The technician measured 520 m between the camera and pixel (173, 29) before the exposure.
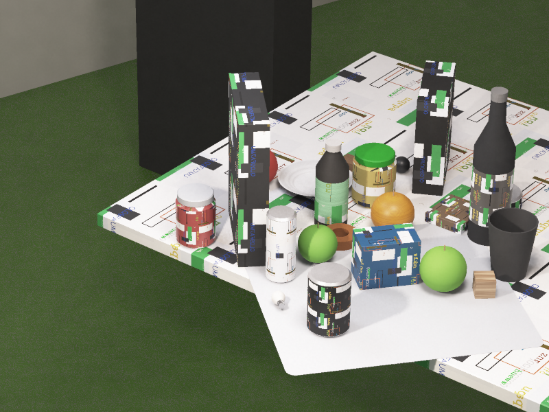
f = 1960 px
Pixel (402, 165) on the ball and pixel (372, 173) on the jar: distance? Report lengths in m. About 0.16 m apart.
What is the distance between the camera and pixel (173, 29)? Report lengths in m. Roughly 5.28 m. The 520 m figure must have the wrong number or unit.
